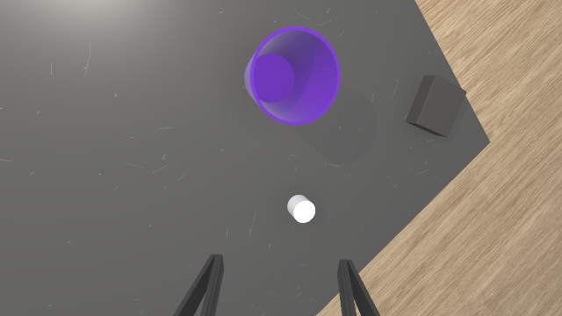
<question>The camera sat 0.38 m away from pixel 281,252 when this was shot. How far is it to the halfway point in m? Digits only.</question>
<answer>0.19</answer>
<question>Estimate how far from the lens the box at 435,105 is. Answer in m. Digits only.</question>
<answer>0.378</answer>
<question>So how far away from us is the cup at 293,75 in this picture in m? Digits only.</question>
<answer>0.338</answer>
